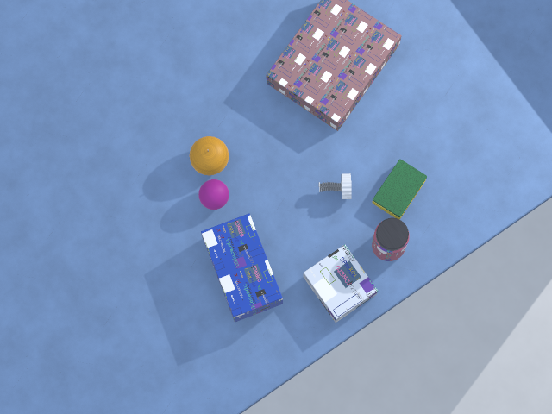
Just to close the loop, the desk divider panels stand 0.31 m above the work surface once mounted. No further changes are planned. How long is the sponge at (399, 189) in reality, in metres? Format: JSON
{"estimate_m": 0.1}
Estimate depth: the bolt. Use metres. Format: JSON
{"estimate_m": 2.81}
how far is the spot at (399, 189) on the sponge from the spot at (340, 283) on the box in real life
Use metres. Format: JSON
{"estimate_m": 0.21}
